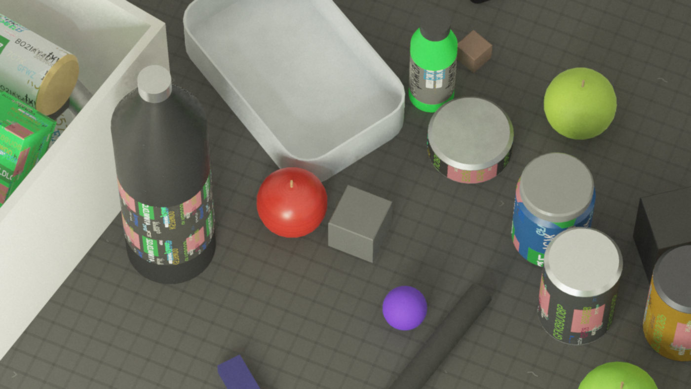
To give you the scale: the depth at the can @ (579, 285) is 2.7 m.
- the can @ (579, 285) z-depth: 2.7 m
